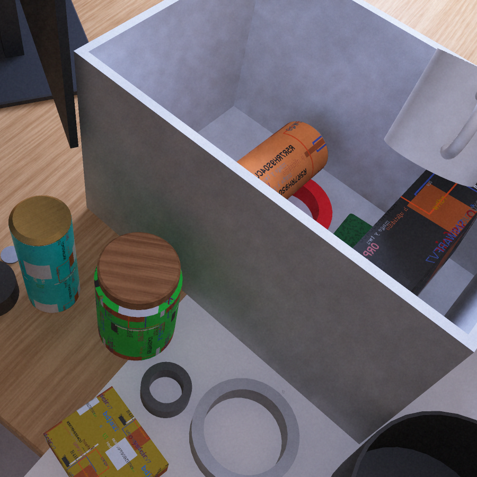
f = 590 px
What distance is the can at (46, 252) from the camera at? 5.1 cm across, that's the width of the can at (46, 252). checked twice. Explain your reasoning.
Actual size ≈ 5.1 cm, as given
Edge pixels: (18, 261), (75, 246)
Size in the image = √((75 - 18)² + (261 - 246)²) = 59 px
Distance = focal length · actual size / size in the image = 590 · 5.1 / 59 = 51.0 cm
